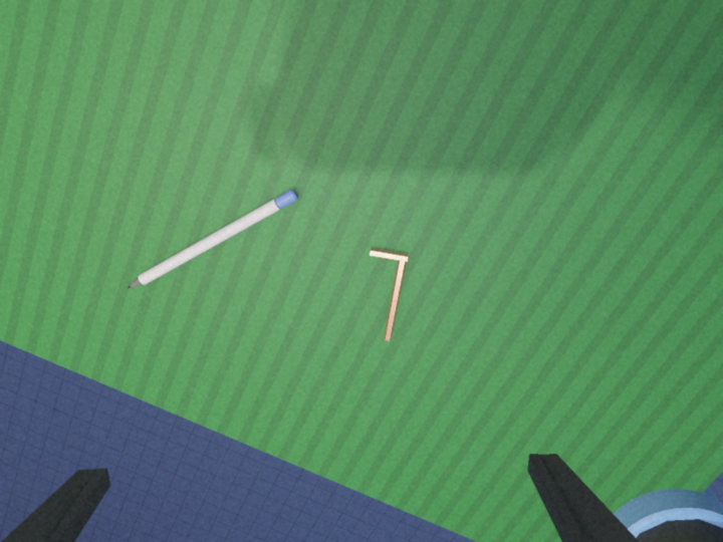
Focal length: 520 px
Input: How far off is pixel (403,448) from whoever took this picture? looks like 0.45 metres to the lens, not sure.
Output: 0.37 metres
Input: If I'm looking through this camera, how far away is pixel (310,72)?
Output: 0.286 metres
